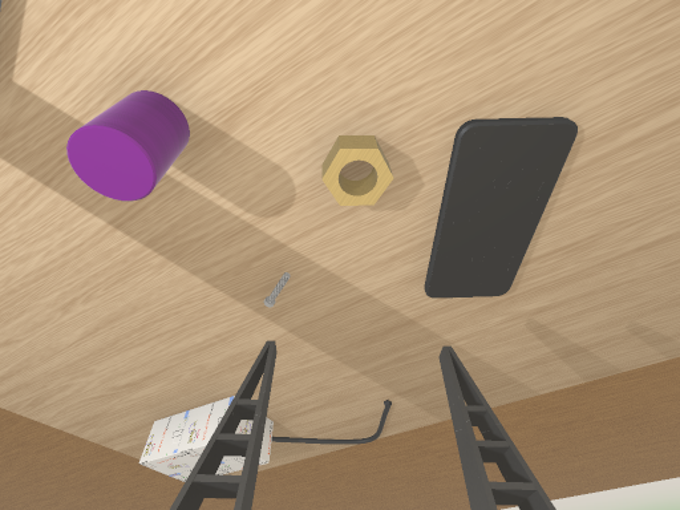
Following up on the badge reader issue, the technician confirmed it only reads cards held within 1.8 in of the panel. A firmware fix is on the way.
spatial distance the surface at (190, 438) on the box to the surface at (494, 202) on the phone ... 16 in
